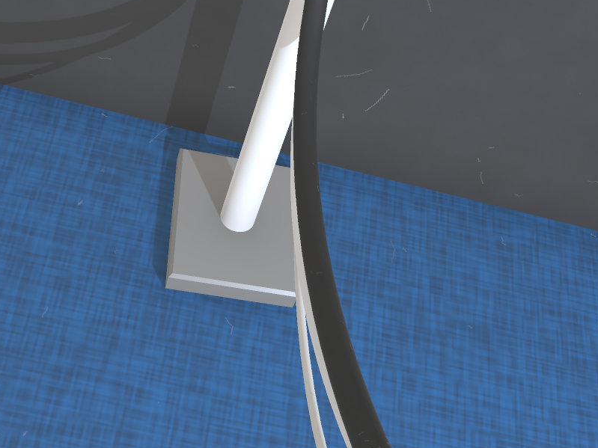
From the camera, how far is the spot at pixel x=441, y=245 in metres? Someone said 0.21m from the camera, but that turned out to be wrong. Around 0.827 metres.
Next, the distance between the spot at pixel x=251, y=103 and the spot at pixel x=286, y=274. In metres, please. roughly 0.121 metres
